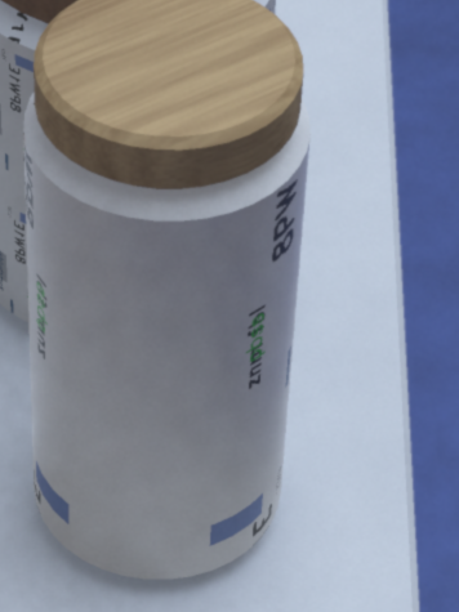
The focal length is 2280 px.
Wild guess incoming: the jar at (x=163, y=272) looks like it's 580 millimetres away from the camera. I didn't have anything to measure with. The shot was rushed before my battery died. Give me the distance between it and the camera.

498 millimetres

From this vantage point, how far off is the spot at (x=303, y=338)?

643 millimetres

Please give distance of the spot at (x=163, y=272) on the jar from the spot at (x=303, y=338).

151 millimetres

